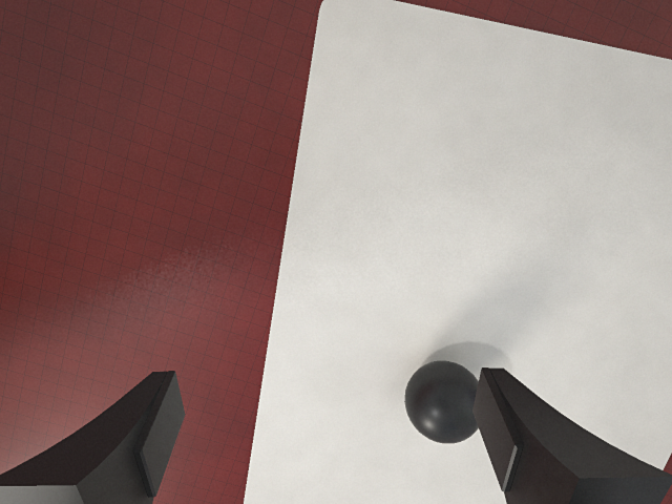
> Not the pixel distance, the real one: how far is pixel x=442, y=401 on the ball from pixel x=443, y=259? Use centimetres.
9.7 cm
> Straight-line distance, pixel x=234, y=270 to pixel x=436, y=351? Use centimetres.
16.4 cm
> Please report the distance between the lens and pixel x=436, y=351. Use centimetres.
34 cm
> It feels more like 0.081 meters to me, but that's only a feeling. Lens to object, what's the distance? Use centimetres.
34 cm
